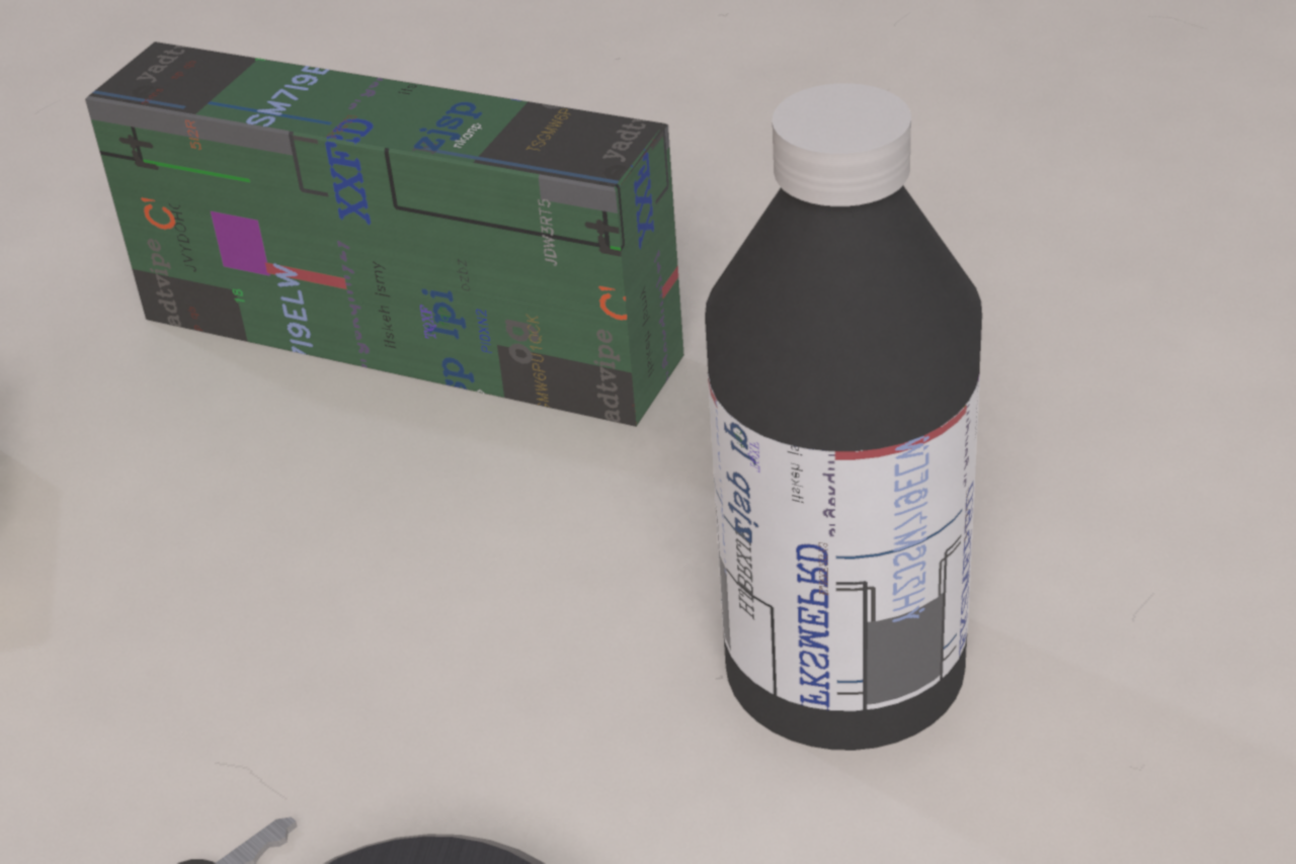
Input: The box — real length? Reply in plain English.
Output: I make the box about 7 in.
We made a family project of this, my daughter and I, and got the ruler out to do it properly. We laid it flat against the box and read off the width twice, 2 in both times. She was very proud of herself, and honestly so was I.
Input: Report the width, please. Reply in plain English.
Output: Based on your figure, 2 in.
